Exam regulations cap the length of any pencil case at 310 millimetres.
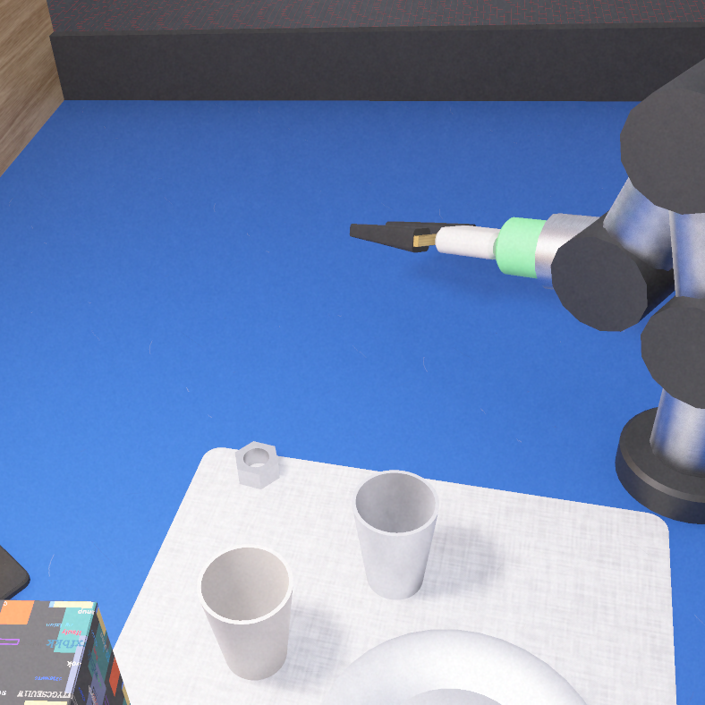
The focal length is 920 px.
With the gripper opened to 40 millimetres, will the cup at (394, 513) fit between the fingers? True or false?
false
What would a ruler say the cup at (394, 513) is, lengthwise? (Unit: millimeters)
103 millimetres
